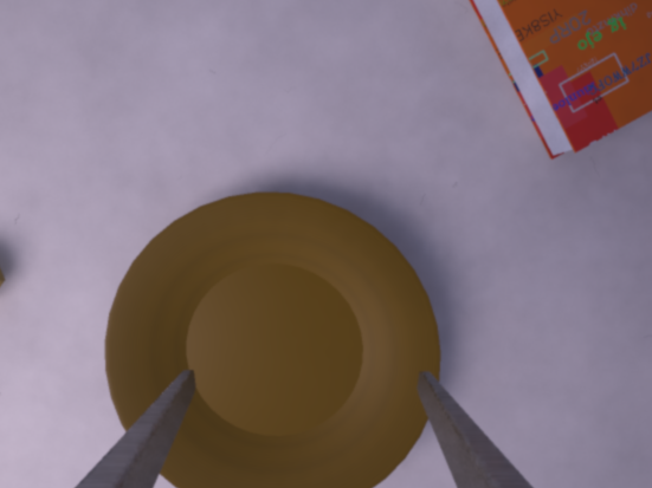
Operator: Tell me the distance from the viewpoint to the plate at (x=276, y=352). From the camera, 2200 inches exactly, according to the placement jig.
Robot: 2200 inches can't be right. It looks like about 7.7 inches.
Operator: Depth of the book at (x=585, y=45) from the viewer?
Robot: 7 inches
